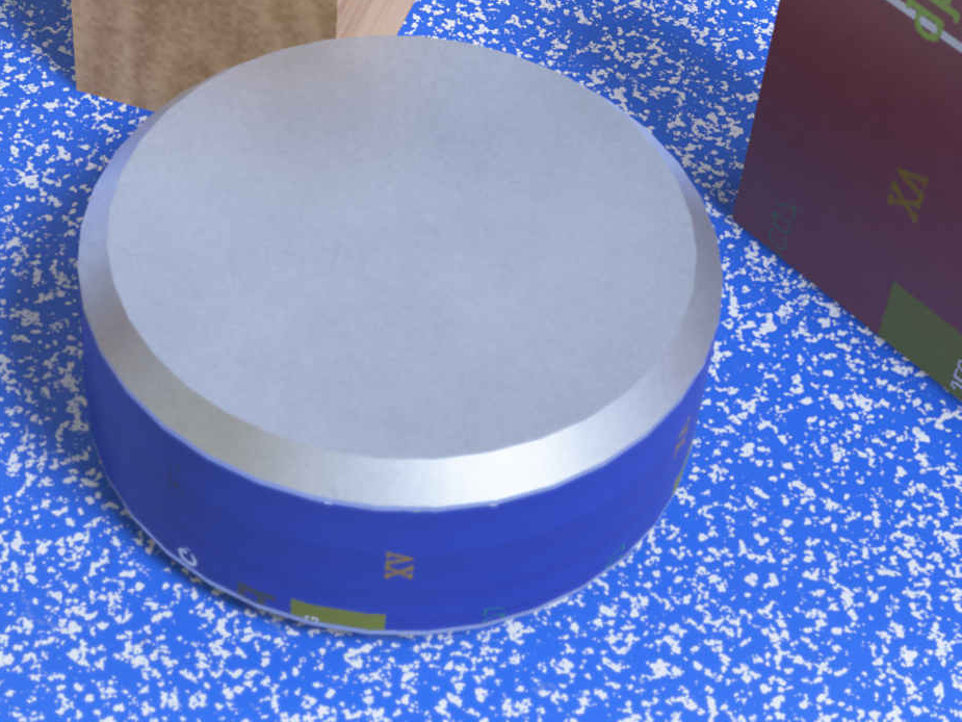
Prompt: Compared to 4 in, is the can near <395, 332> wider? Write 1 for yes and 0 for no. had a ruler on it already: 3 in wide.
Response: 0

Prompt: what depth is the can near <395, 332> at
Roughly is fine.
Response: Approx. 11 in.

